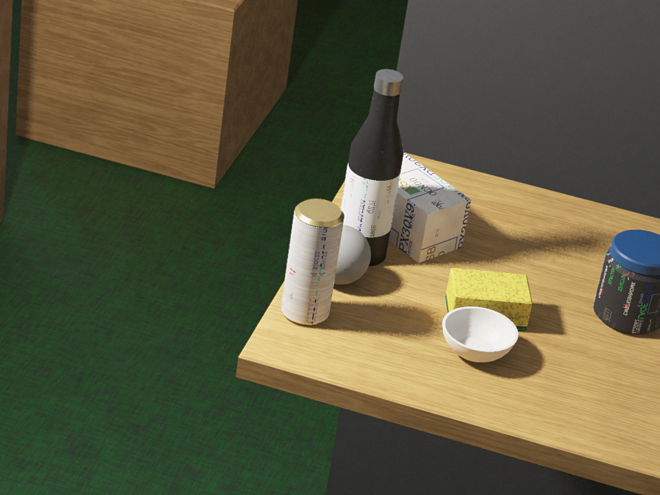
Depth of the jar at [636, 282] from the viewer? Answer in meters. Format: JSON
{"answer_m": 2.07}

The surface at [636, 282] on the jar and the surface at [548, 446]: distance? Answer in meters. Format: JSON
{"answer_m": 0.25}

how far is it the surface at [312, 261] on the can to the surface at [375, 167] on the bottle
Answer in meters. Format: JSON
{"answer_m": 0.15}

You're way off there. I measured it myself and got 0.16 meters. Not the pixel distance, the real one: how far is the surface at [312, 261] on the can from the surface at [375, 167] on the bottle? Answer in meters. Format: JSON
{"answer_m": 0.16}

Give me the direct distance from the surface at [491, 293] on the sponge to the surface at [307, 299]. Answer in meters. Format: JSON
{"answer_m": 0.21}

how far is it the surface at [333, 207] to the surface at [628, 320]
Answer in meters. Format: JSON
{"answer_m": 0.38}

